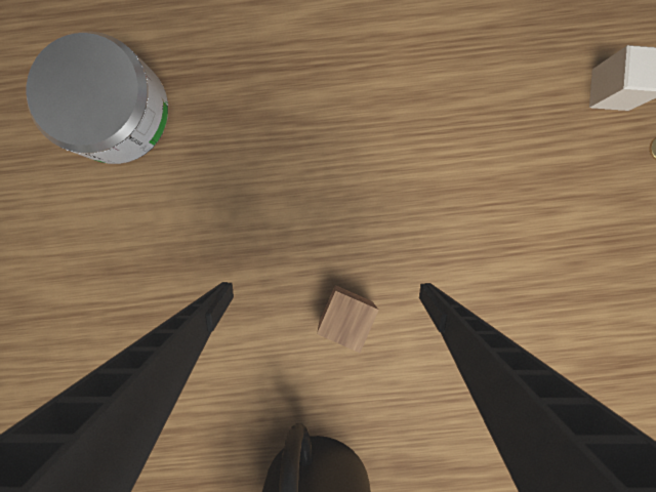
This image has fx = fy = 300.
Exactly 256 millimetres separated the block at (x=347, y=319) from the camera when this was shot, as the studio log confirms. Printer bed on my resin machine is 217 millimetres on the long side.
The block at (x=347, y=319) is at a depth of 256 millimetres.
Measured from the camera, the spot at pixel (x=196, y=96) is 300 millimetres away.
